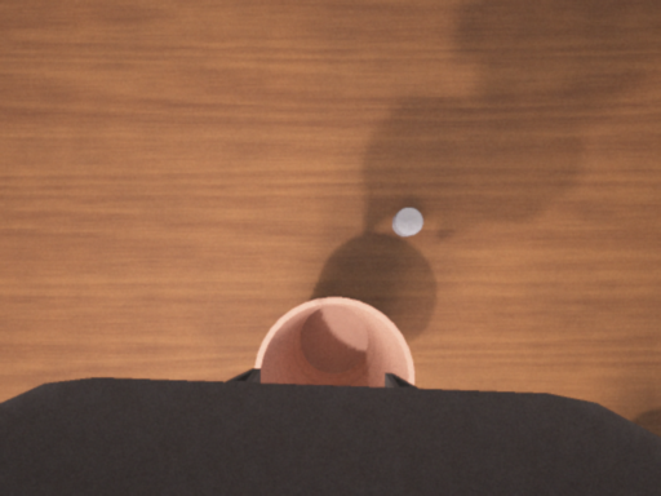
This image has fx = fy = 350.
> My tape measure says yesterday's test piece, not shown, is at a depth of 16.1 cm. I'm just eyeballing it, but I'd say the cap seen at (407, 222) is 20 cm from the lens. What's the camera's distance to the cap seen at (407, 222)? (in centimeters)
Roughly 26.9 cm.
